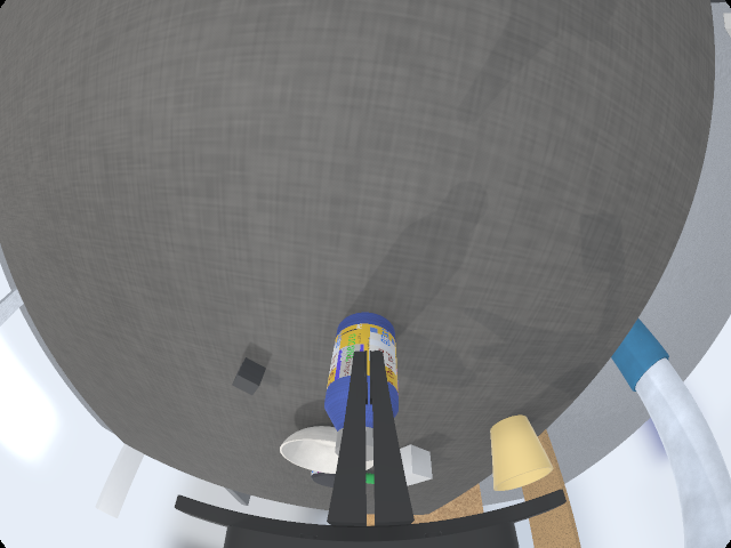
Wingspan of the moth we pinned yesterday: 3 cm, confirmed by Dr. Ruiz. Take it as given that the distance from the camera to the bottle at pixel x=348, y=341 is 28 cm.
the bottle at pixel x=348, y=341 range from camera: 28 cm
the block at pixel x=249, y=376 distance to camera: 35 cm
